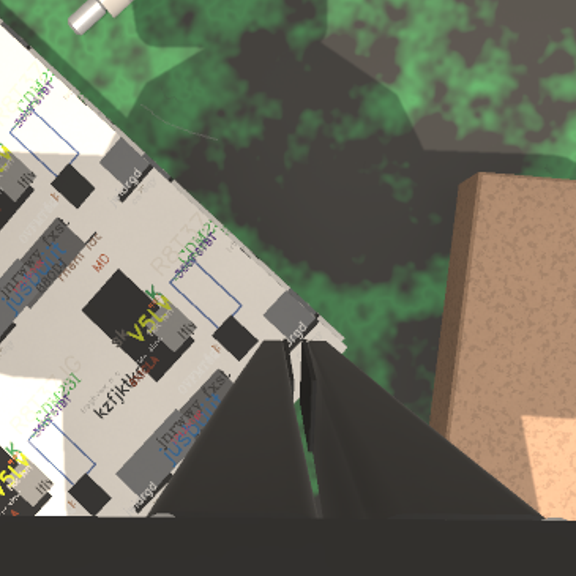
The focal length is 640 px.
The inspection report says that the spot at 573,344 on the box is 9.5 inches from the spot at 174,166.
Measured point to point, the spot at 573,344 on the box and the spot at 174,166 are 9.5 inches apart.
